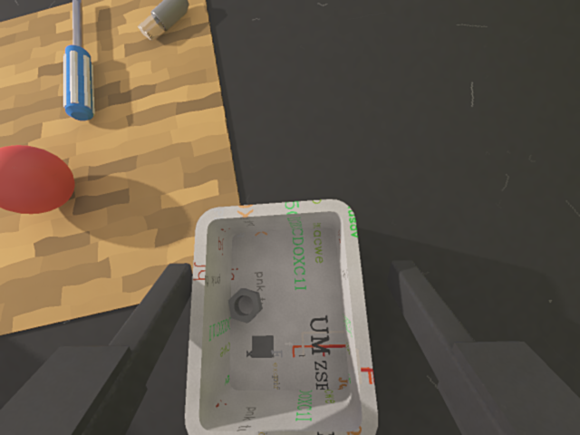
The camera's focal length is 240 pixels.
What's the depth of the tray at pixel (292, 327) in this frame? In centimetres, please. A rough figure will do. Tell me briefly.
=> The tray at pixel (292, 327) sits 14 cm from the camera.
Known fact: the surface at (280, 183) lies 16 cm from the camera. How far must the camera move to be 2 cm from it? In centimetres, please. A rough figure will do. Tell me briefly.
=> It works out to 14 cm.
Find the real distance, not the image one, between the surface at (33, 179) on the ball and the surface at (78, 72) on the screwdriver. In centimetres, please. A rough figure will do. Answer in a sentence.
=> Between the surface at (33, 179) on the ball and the surface at (78, 72) on the screwdriver, the distance is 10 cm.
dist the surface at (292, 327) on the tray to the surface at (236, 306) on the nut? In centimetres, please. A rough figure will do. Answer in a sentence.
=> From the surface at (292, 327) on the tray to the surface at (236, 306) on the nut it is 3 cm.
